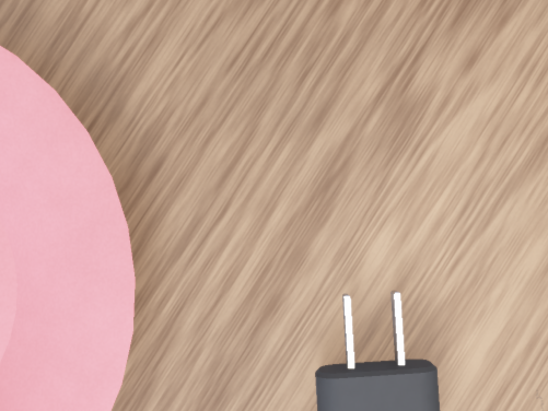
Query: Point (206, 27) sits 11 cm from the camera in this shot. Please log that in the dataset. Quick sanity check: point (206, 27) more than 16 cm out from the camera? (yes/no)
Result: no
